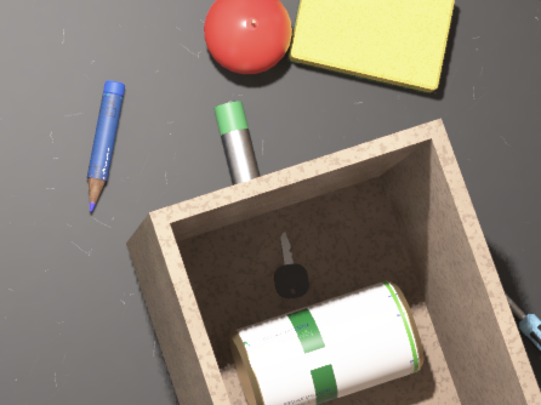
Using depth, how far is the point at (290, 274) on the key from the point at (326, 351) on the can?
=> approx. 0.09 meters
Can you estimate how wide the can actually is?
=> approx. 0.07 meters
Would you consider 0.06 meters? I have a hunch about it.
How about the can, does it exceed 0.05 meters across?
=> yes
